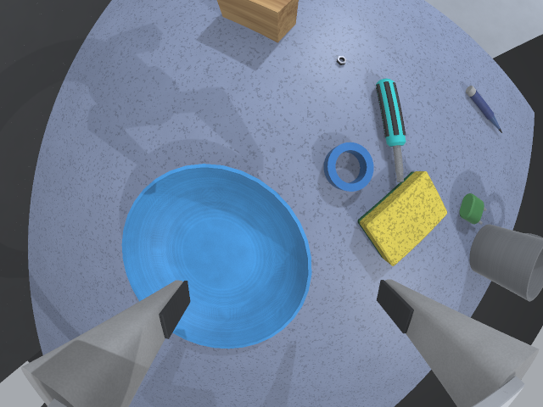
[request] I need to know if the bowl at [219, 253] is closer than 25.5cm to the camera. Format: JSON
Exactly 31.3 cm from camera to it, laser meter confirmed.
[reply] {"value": false}
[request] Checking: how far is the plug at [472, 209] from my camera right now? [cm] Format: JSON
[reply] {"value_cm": 27.1}
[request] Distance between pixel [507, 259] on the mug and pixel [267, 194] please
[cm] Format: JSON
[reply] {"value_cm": 39.4}
